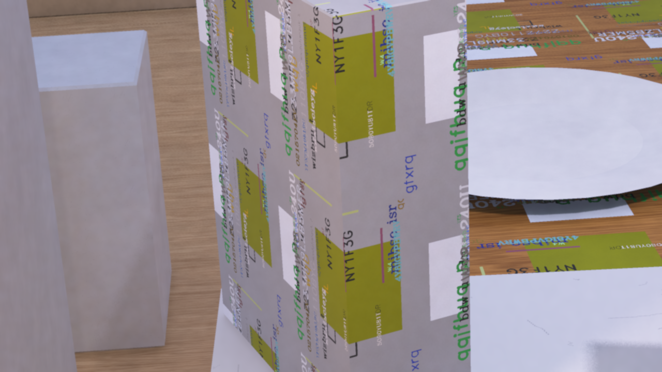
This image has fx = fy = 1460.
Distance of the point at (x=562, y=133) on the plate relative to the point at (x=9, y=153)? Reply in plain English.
The distance from the point at (x=562, y=133) on the plate to the point at (x=9, y=153) is 692 mm.
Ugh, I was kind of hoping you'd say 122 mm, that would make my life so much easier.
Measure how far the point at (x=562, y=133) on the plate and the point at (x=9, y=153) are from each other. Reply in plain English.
Between the point at (x=562, y=133) on the plate and the point at (x=9, y=153), the distance is 692 mm.
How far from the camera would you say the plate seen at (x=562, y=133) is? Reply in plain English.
The depth of the plate seen at (x=562, y=133) is 1086 mm.
